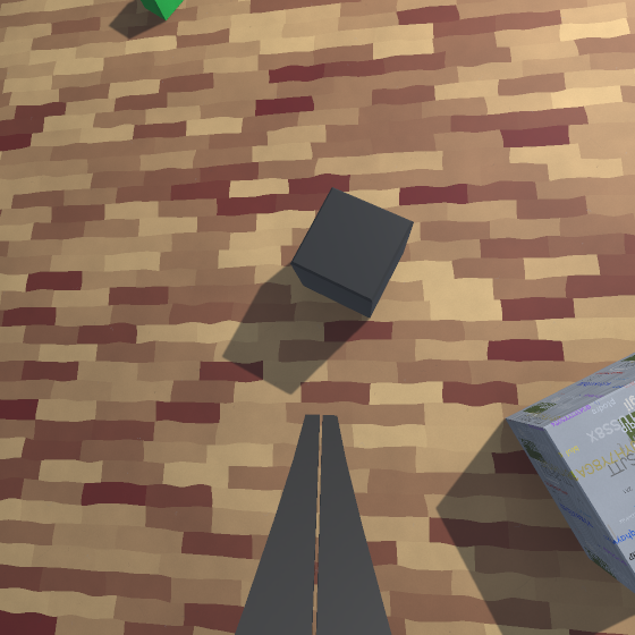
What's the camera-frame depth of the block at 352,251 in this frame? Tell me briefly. 8 inches or so.
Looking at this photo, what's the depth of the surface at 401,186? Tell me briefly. 10.3 inches or so.
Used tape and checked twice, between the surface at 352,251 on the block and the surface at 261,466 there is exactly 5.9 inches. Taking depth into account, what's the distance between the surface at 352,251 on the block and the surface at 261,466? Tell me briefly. That's given as 5.9 inches.
